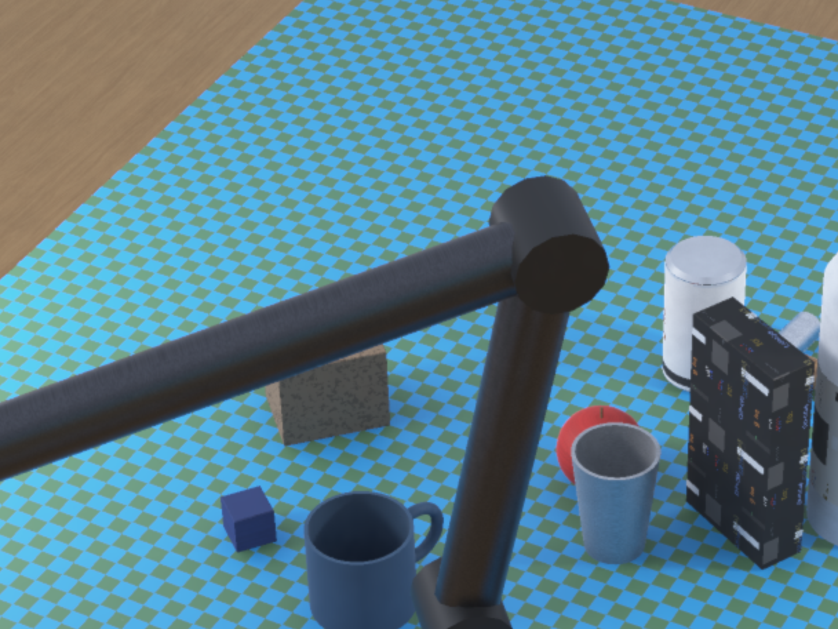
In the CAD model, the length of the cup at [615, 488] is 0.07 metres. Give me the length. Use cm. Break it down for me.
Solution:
Real size ≈ 7.0 cm (given)
There's nothing to calculate: the length is 7.0 cm.
